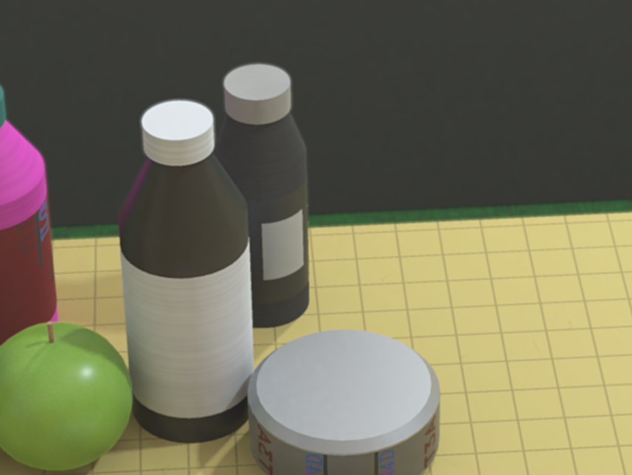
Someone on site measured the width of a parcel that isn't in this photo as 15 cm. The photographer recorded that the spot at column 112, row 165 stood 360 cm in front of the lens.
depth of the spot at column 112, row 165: 360 cm
